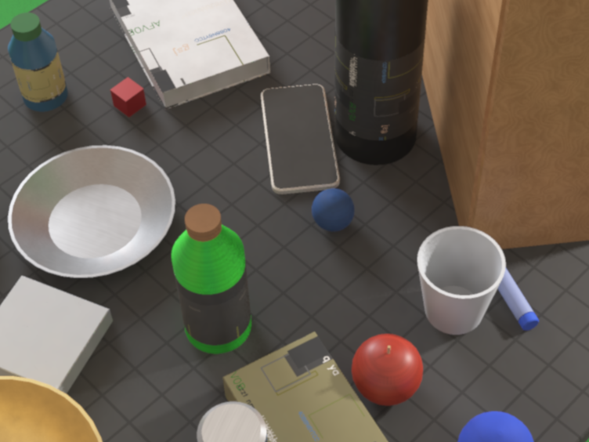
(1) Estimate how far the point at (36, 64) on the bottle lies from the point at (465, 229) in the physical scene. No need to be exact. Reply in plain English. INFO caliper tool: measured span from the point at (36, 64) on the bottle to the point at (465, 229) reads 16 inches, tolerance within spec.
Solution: According to the information above, 16 inches.
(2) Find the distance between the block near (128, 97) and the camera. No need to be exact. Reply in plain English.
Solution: 41 inches from the camera.
